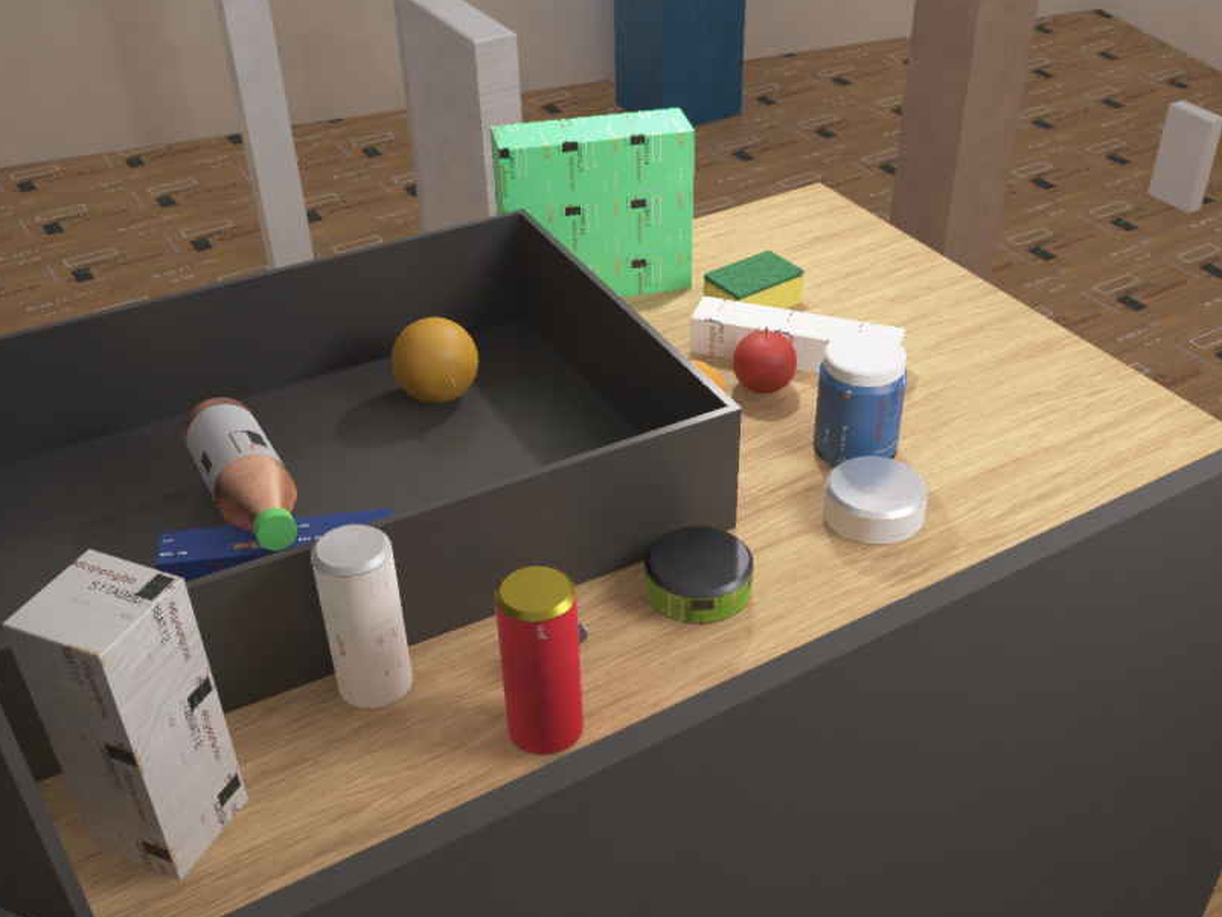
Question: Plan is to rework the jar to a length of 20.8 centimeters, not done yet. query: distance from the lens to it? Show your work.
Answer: Real size ≈ 10.8 cm
Endpoints: (855, 458), (867, 332)
Size in the image = sqrt((867 - 855)^2 + (458 - 332)^2) = 127 px
Focal length ≈ 1360 px
Distance from the camera = focal length * real size / size in the image = 1360 * 10.8 / 127 = 115.7 cm
